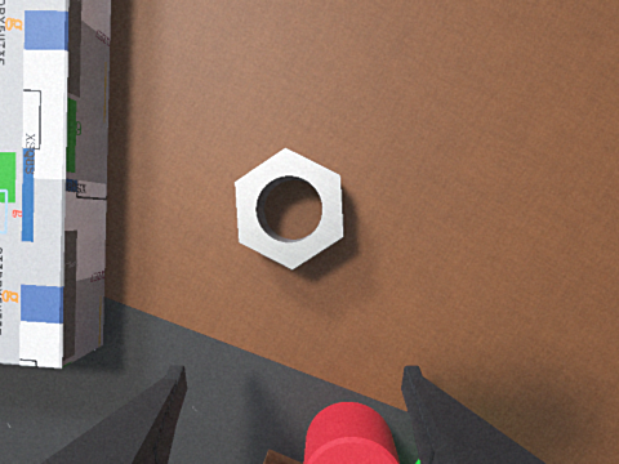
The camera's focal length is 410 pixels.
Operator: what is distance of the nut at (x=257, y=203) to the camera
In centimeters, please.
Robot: Roughly 15.3 cm
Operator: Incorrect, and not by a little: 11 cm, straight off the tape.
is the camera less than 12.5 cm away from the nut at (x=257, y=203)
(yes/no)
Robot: Yes
